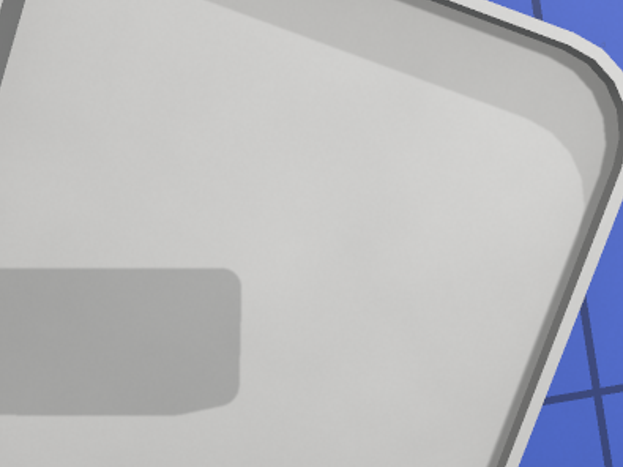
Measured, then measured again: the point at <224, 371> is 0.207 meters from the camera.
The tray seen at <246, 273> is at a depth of 0.204 meters.
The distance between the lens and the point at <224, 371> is 0.207 meters.
